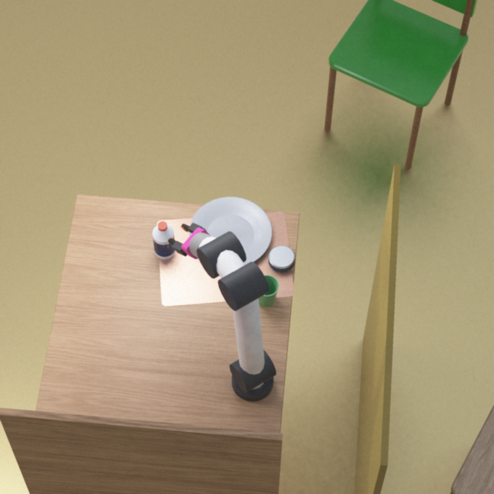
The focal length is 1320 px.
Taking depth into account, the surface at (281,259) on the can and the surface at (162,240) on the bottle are 0.38 metres apart.
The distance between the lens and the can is 4.17 metres.
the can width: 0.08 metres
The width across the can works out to 0.08 metres.
